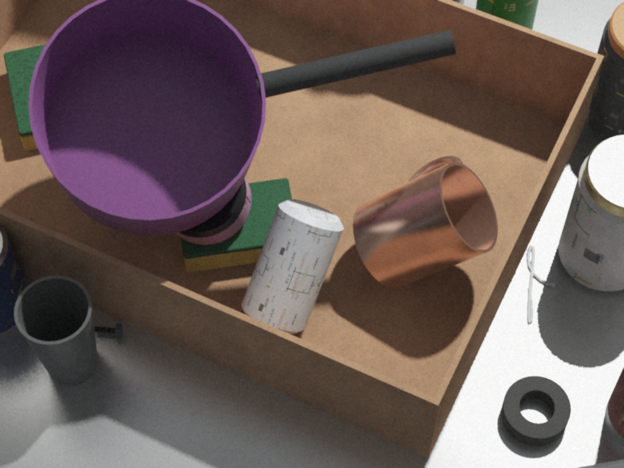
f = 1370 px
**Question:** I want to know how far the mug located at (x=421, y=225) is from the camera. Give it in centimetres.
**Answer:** It's roughly 122.4 cm from the lens.

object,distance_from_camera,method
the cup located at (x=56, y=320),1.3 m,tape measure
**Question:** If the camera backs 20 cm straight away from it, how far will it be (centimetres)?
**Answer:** That would be 150 cm.

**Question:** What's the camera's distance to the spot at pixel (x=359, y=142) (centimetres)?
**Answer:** Depth: 145.1 cm.

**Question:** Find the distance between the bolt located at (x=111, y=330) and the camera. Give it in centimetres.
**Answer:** It's 133.3 cm away.

